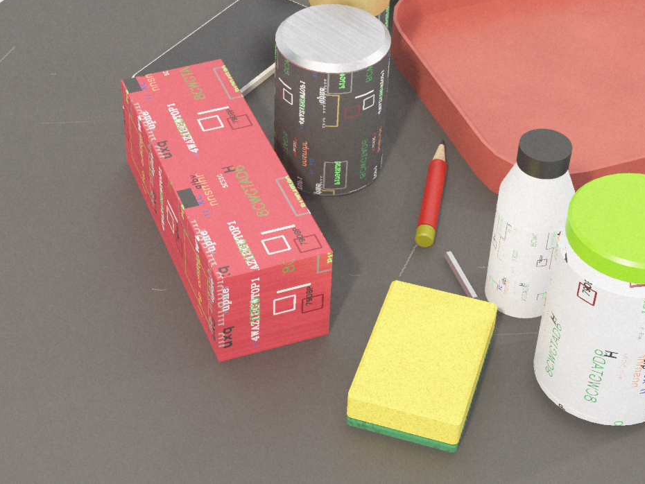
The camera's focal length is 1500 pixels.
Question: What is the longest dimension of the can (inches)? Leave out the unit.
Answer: 5

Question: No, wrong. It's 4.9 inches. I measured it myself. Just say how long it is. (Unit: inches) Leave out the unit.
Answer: 4.9

